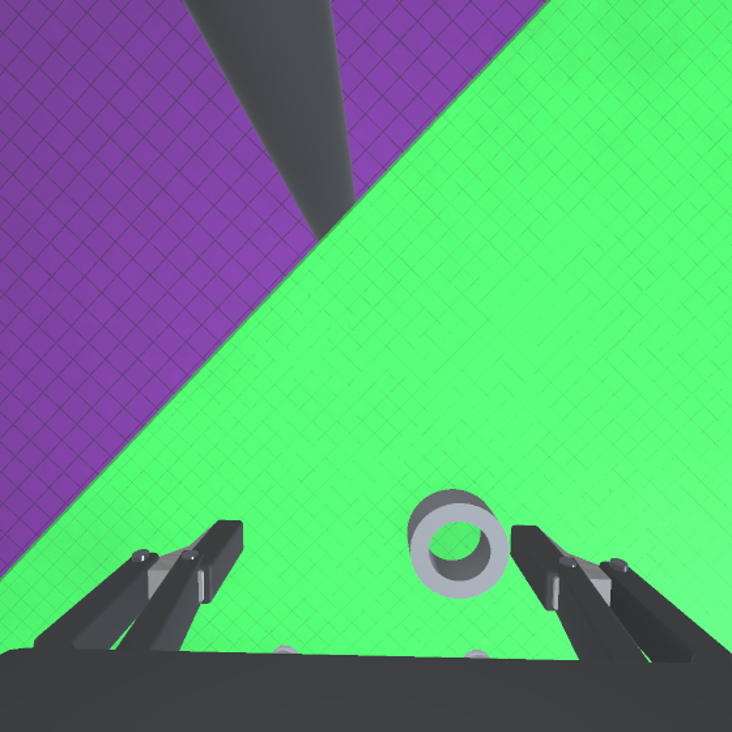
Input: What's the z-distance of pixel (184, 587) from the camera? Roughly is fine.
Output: 0.1 m
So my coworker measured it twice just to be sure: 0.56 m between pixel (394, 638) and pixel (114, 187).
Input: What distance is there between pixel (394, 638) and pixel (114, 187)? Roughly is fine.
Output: 0.56 m
